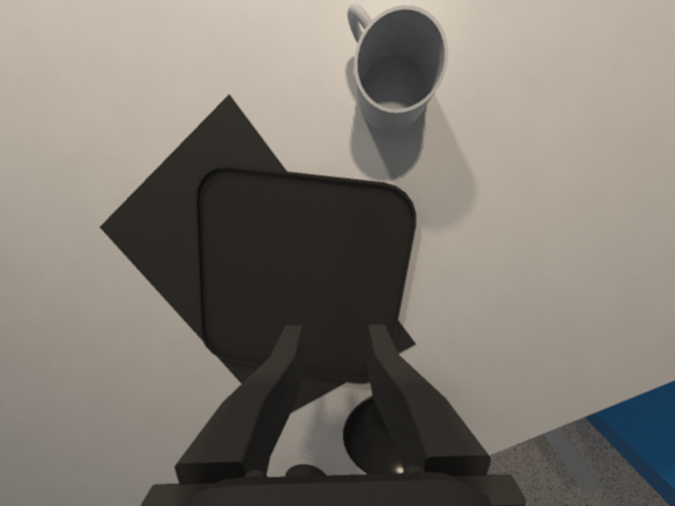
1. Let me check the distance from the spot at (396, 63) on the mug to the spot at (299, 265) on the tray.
The distance is about 28.2 centimetres.
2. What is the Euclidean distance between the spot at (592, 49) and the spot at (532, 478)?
Around 210.6 centimetres.
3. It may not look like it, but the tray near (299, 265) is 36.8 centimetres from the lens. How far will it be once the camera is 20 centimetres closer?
Going by the figure you gave, it's 16.8 centimetres.
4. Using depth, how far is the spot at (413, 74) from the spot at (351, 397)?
It comes to 47.8 centimetres.
